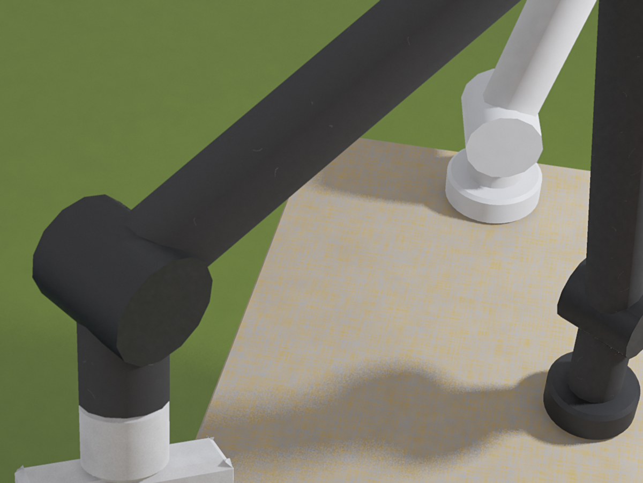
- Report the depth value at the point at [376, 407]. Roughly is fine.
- 112 centimeters
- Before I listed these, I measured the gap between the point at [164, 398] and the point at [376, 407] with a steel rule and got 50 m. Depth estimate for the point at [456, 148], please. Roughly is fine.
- 252 centimeters
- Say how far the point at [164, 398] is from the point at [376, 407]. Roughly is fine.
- About 50 centimeters, going by the photo. Is 50 m a typo?
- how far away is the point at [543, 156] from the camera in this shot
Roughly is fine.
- 250 centimeters
